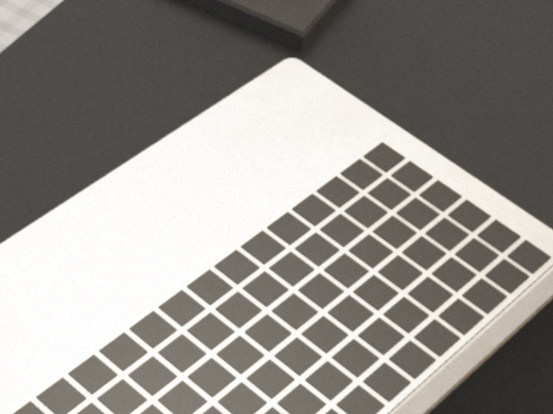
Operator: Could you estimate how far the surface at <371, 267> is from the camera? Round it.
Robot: It's 73 centimetres away.
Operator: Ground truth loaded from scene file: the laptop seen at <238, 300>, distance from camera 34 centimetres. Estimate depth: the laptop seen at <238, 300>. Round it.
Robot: It's 34 centimetres away.
